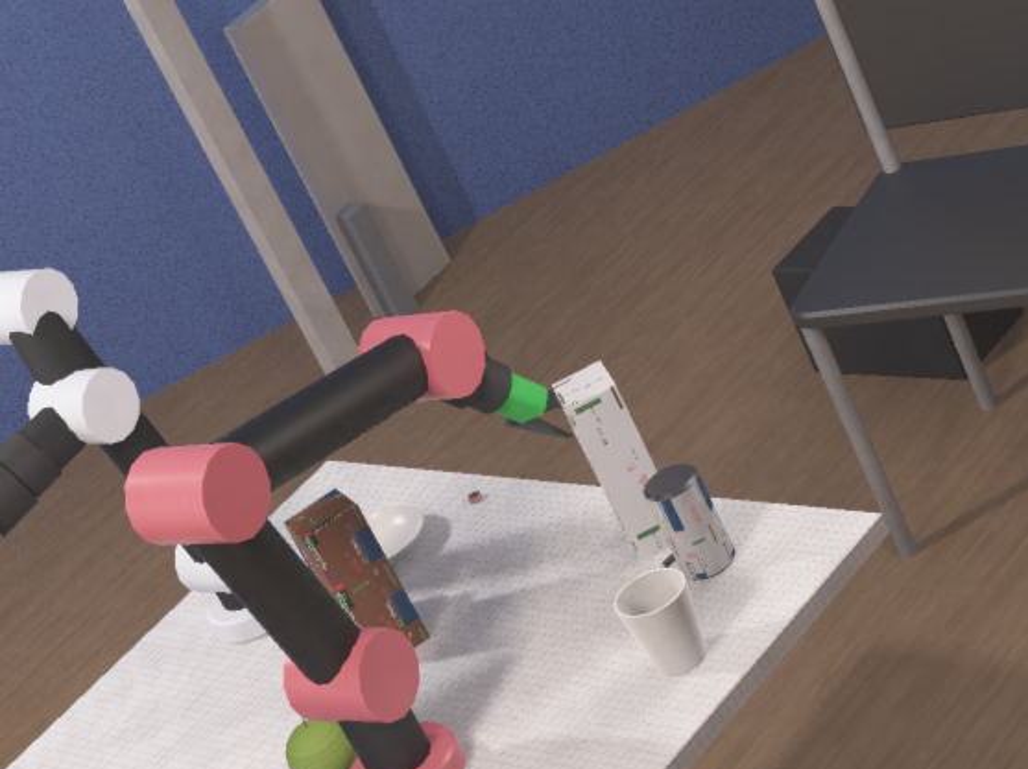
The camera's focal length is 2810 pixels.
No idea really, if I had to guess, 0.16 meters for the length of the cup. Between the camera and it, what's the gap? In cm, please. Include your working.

True span ≈ 11.5 cm
Edge pixels: (640, 575), (687, 669)
Apparent span = √((687 - 640)² + (669 - 575)²) = 105 px
Depth = focal length × true span / apparent span = 2810 × 11.5 / 105 = 307.8 cm
